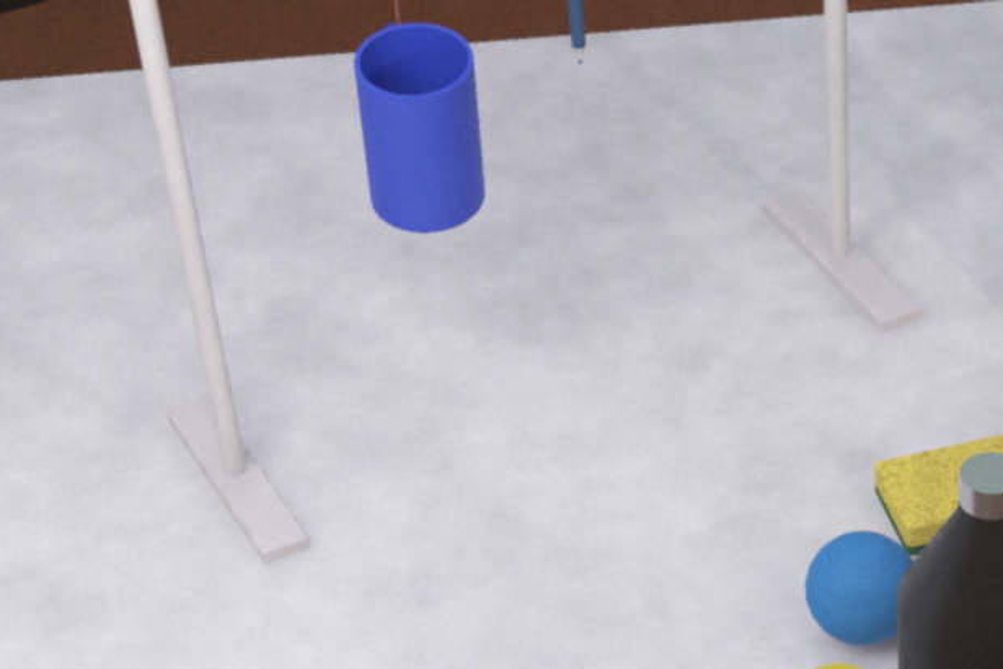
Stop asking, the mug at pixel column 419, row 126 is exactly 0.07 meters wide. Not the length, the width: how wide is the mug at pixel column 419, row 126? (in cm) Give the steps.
Actual span = 7.0 cm (from the question)
There's nothing to calculate: the width is 7.0 cm.
